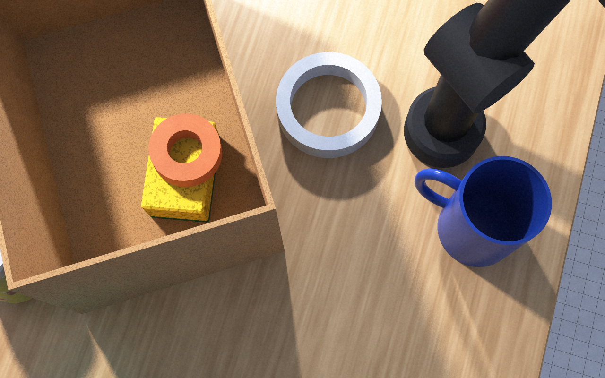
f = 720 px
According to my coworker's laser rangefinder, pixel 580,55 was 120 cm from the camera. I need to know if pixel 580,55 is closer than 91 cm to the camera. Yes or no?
no
